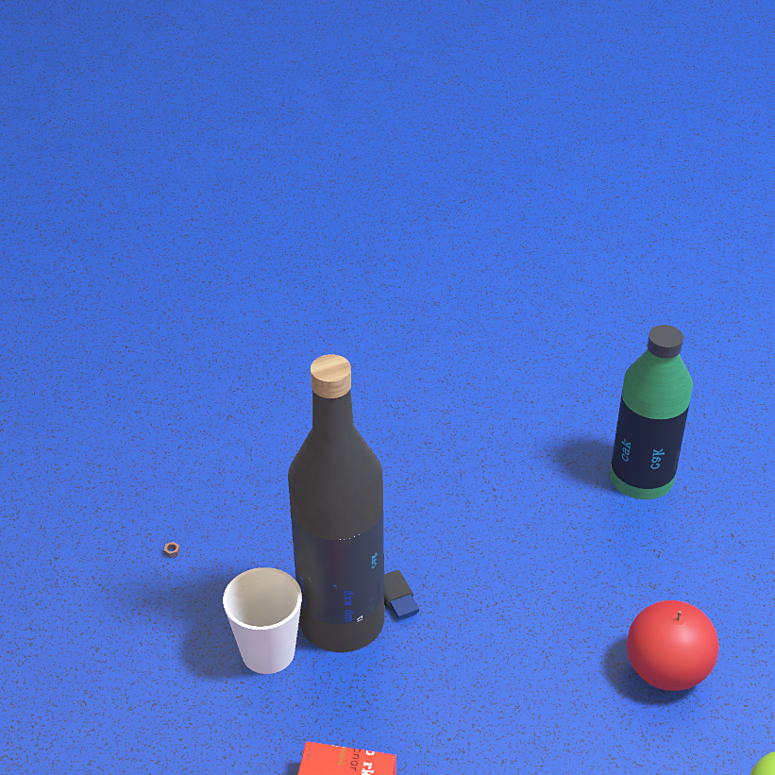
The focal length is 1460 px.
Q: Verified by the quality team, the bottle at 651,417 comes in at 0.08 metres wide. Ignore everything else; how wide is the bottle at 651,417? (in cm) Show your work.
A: Real span ≈ 8.0 cm (as stated)
Answer: 8.0 cm
